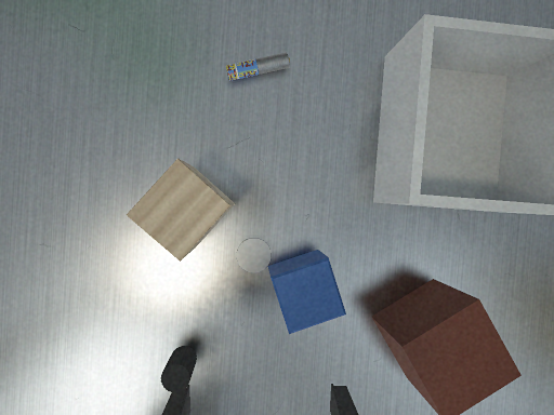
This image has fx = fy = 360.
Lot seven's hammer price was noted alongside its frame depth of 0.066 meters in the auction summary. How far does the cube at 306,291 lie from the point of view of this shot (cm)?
22.7

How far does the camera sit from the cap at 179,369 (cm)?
23.2

